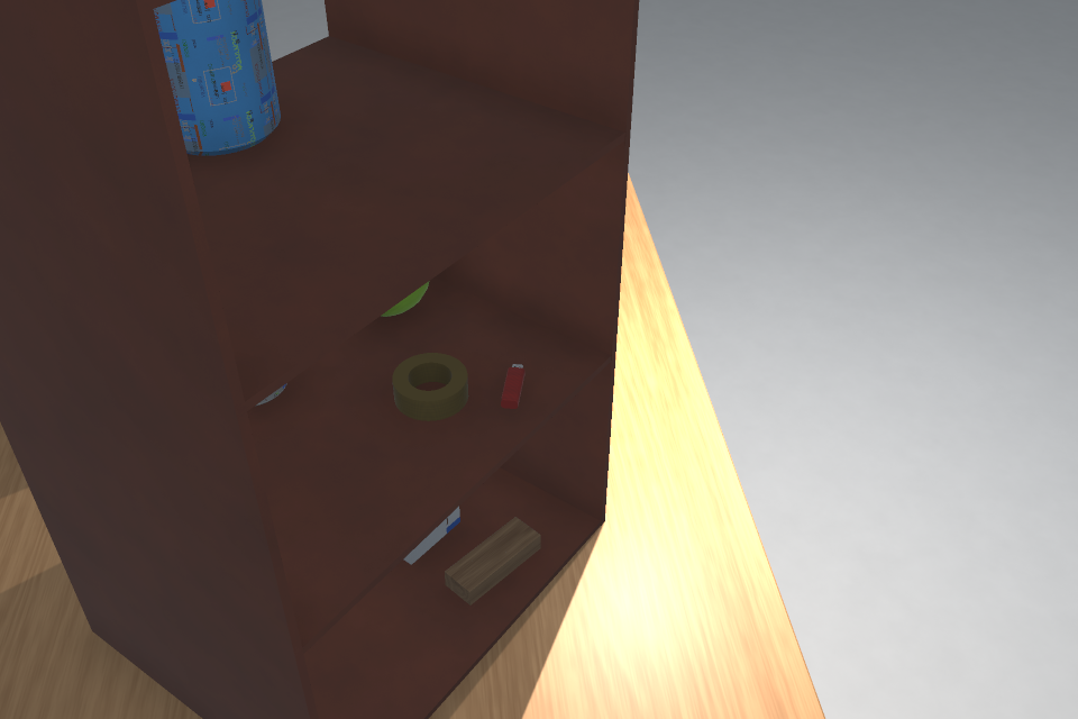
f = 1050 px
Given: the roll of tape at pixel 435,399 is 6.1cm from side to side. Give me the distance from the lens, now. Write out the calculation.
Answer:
Actual span ~ 6.1 cm (as stated)
Opposite edges: (393, 387), (467, 387)
Span in the image = 467 - 393 = 74 px
Distance = focal length * actual span / span in the image = 1050 * 6.1 / 74 = 86.6 cm
